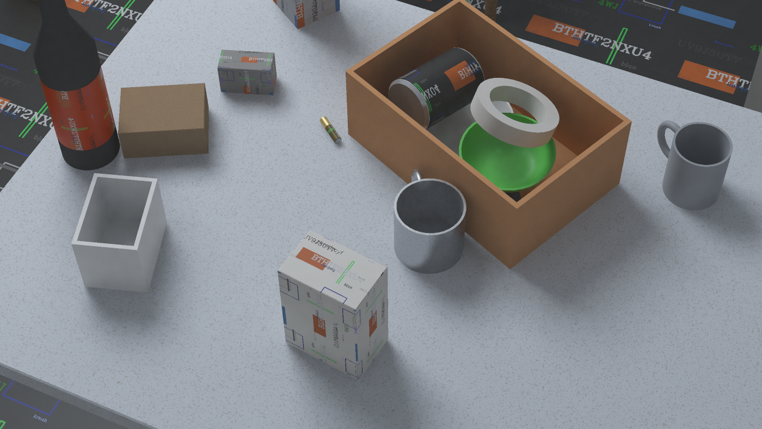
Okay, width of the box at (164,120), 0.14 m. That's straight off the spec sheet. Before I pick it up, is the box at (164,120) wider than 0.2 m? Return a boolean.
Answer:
false
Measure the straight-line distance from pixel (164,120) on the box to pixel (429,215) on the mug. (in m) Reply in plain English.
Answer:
It comes to 0.44 m.
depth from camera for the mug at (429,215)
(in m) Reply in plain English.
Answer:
2.09 m.
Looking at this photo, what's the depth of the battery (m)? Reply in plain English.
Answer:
Depth: 2.2 m.
